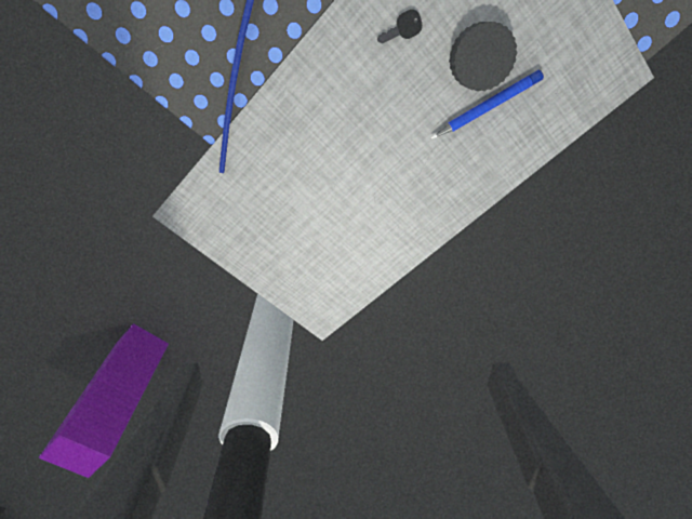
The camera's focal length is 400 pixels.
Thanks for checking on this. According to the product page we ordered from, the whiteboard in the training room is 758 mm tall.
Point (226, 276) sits 1585 mm from the camera.
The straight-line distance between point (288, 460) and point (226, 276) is 1207 mm.
